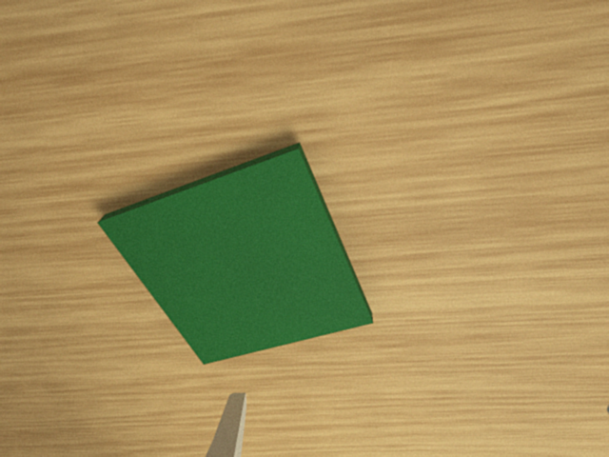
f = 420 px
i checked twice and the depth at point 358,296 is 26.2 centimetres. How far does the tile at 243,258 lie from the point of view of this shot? Depth: 25.2 centimetres.
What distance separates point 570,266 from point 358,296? I get 12.8 centimetres.
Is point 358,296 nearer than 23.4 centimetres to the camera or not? No.
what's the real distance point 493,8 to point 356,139 Straight line: 8.3 centimetres.
